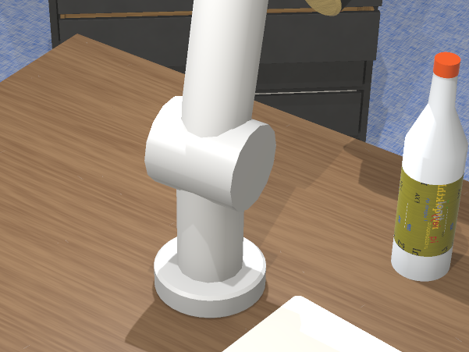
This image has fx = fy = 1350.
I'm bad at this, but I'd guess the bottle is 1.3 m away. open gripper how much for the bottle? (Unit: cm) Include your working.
Distance from the camera ≈ 162.4 cm
Endpoints: (403, 162), (464, 171)
Size in the image = sqrt((464 - 403)^2 + (171 - 162)^2) = 62 px
Real size = distance from the camera * size in the image / focal length = 162.4 * 62 / 1350 = 7.5 cm
